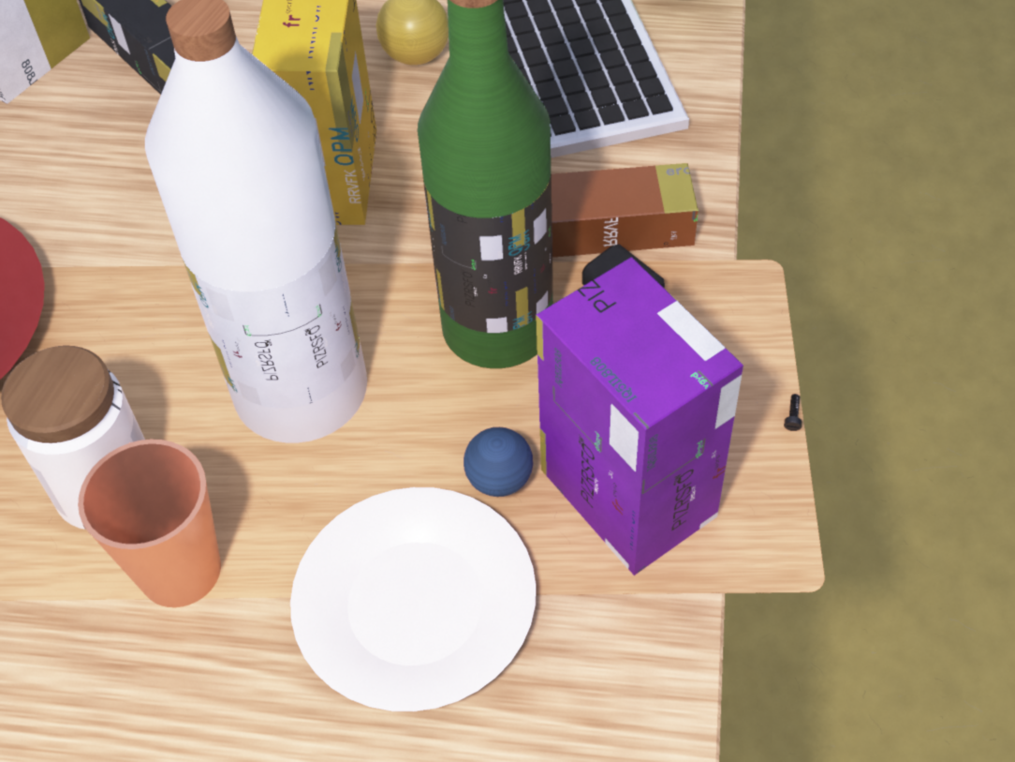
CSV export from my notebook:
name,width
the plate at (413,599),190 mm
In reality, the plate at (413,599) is 190 mm wide.
